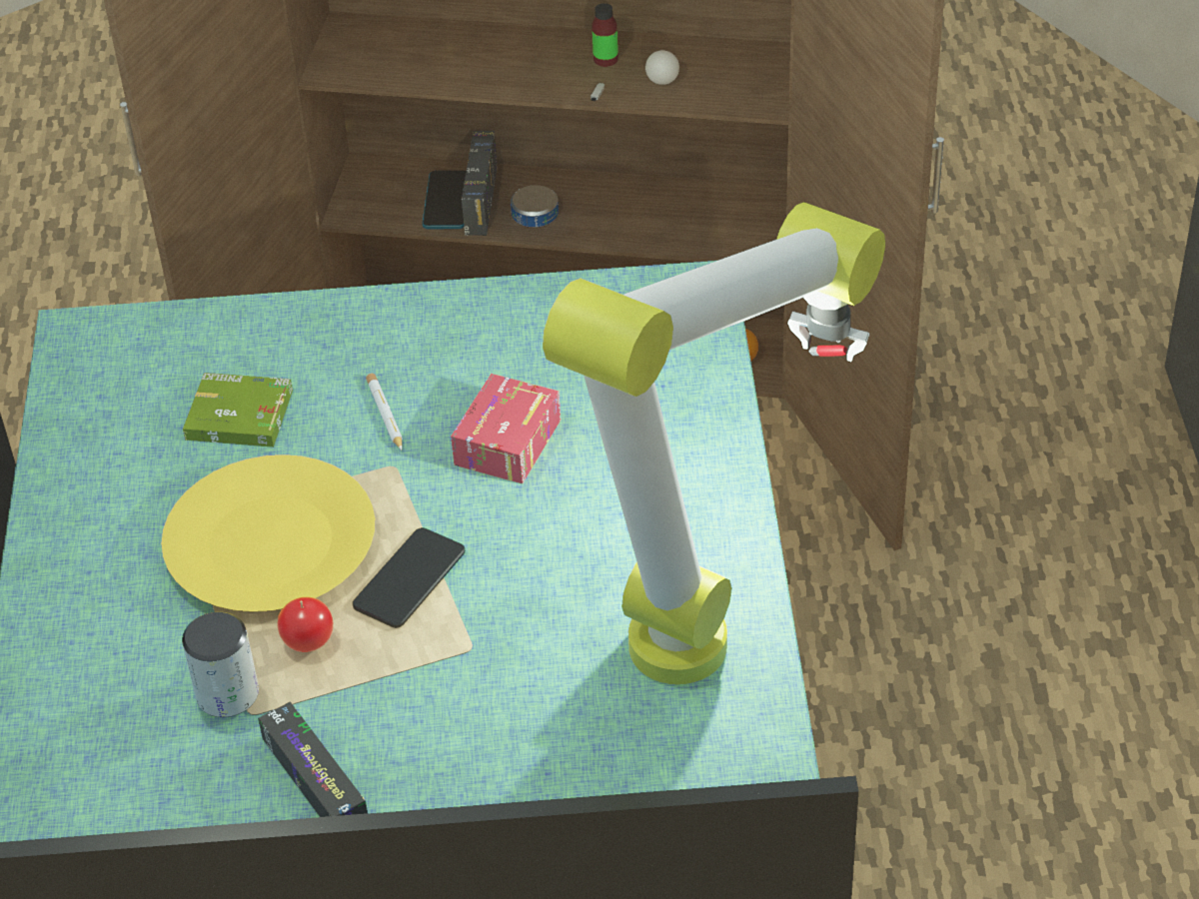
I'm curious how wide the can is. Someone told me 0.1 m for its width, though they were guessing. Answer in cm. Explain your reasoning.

Depth ≈ 274.3 cm
Endpoints: (190, 672), (251, 657)
Size in pixels = √((251 − 190)² + (672 − 657)²) = 63 px
Focal length ≈ 2400 px
True size = depth × size in pixels / focal length = 274.3 × 63 / 2400 = 7.2 cm
